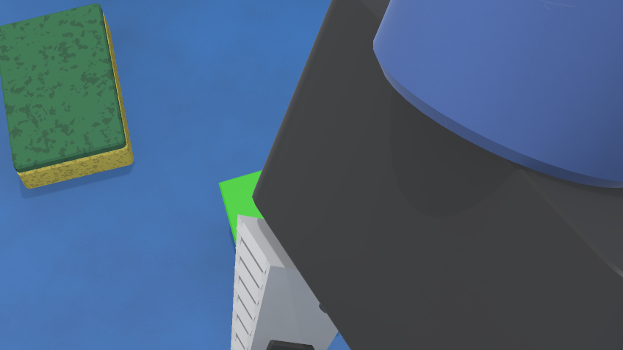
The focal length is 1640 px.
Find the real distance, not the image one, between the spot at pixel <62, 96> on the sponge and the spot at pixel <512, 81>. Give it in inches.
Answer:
Close to 22.6 in.
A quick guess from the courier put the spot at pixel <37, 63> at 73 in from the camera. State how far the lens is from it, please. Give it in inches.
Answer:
Its depth is about 33.7 in.
